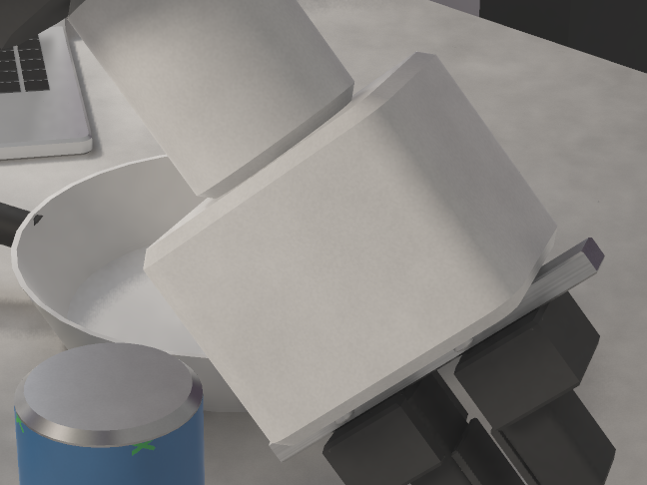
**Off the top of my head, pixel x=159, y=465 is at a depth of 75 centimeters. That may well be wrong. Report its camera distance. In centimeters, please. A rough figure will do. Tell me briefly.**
Around 73 centimeters.

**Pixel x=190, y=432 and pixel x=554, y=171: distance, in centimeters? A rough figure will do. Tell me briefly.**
The distance is about 51 centimeters.

